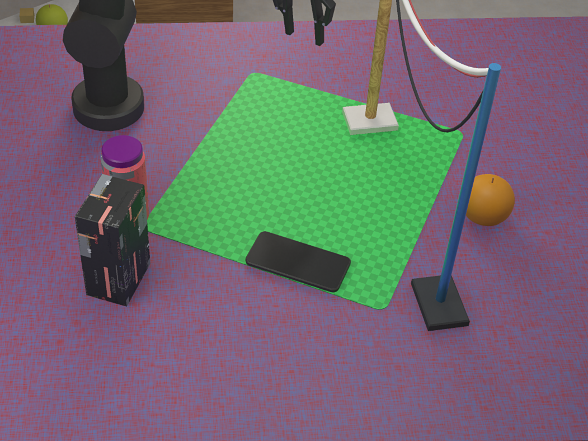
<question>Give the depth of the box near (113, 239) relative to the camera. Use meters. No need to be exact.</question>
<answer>1.4 m or so.</answer>
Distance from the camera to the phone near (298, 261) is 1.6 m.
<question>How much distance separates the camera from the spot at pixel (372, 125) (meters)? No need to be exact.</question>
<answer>The camera is 1.8 m from the spot at pixel (372, 125).</answer>
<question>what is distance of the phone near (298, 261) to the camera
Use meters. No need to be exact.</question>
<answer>I'll go with the given 1.6 m.</answer>
